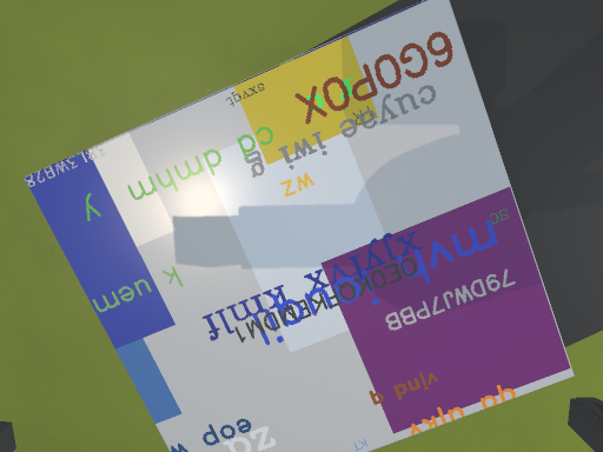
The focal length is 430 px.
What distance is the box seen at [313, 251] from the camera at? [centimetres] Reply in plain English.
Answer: I'd estimate 16.2cm.
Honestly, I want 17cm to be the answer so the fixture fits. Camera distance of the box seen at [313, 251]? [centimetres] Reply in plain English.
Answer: That's 16.2cm.
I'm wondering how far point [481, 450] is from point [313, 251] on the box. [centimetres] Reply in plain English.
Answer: Looks like 18.7cm.
